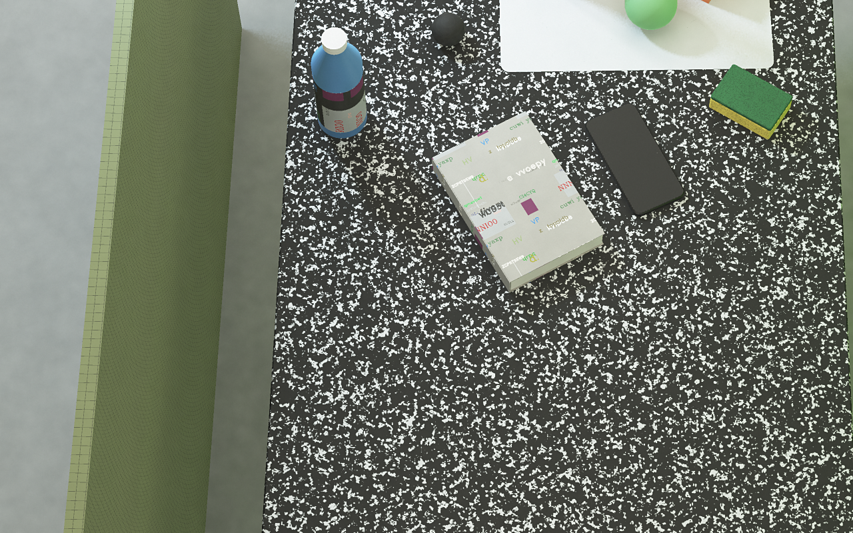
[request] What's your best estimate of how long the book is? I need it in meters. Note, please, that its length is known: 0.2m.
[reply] 0.2m
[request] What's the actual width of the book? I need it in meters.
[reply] 0.14m
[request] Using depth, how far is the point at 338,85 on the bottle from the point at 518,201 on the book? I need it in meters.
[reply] 0.27m
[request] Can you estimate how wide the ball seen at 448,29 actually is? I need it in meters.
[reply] 0.04m
